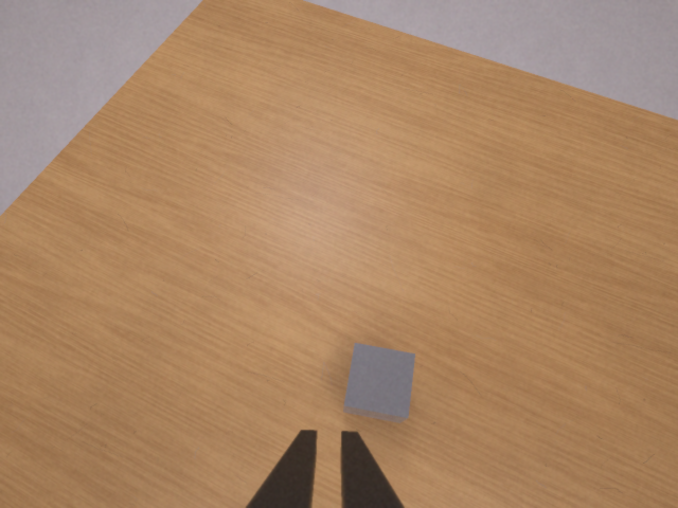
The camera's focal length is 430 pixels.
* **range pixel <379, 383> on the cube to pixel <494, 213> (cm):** 14
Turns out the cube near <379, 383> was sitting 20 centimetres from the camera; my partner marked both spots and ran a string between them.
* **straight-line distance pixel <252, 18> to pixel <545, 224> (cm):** 27
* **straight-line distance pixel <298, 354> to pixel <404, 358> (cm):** 6
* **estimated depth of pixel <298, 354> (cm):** 23
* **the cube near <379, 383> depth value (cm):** 20
